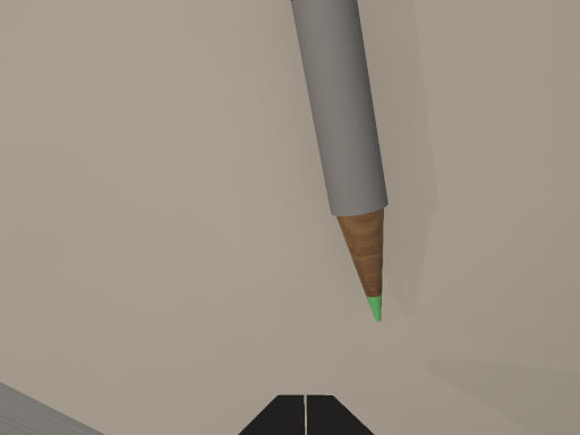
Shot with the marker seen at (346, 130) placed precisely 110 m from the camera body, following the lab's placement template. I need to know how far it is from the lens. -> About 108 mm, going by the photo. Is 110 m a typo?
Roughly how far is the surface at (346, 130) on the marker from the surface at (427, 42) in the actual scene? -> 42 mm
